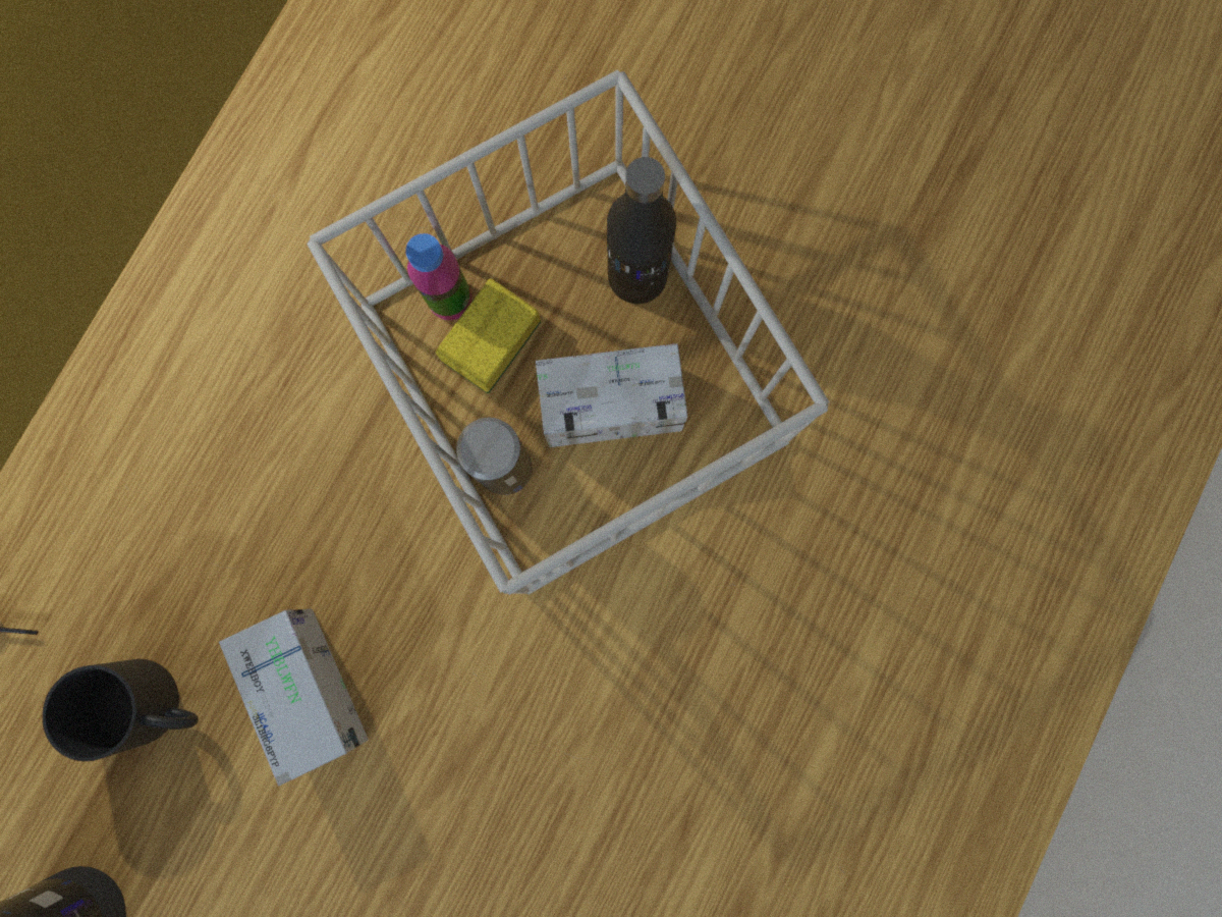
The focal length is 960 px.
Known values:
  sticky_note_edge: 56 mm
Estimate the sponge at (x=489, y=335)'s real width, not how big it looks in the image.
Roughly 64 mm
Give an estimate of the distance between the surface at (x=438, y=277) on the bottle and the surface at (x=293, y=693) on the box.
Roughly 383 mm
